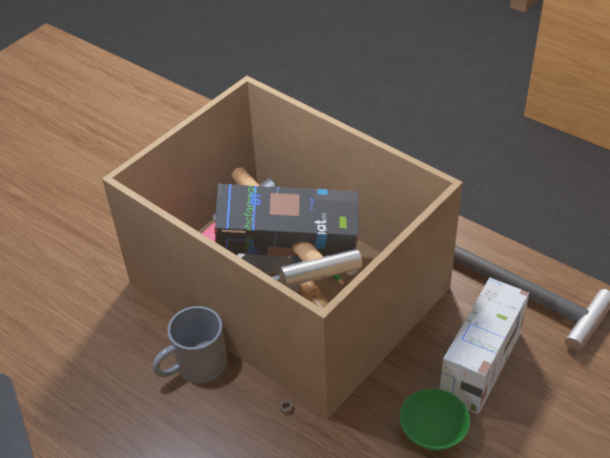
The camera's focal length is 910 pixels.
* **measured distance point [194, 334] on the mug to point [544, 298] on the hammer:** 52 cm.
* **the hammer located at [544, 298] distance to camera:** 135 cm.
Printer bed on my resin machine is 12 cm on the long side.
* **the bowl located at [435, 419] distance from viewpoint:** 124 cm.
